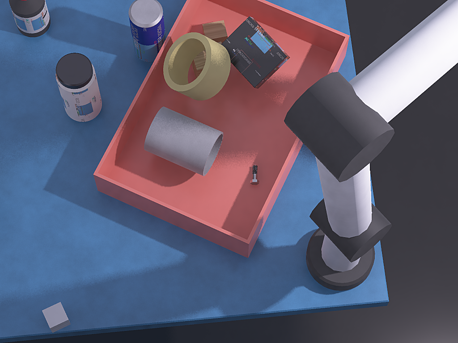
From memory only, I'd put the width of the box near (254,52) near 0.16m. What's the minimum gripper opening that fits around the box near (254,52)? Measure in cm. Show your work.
Depth ≈ 201.5 cm
Edges: (234, 31), (273, 73)
Size in pixels = √((273 - 234)² + (73 - 31)²) = 57 px
Focal length ≈ 1290 px
Physical size = depth × size in pixels / focal length = 201.5 × 57 / 1290 = 8.9 cm
